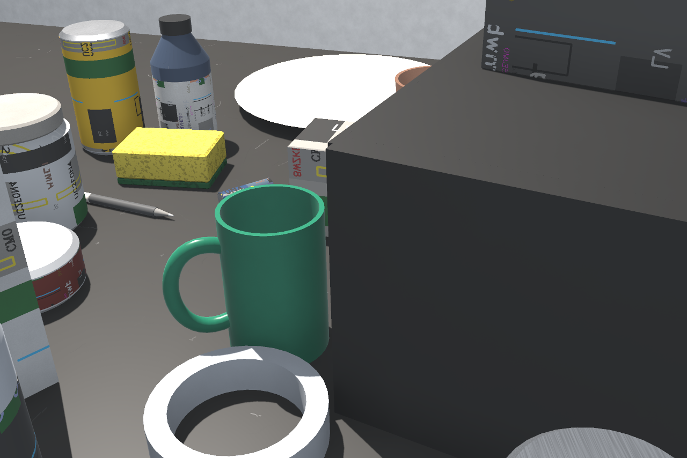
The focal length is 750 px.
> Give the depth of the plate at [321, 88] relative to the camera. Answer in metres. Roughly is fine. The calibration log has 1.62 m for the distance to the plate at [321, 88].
1.62 m
